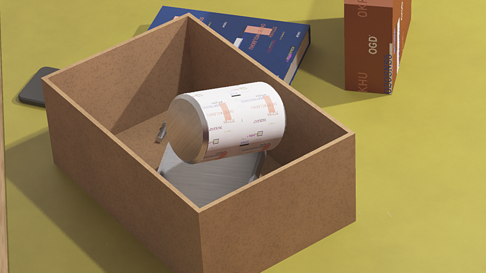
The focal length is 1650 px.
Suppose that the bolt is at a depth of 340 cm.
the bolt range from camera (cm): 340
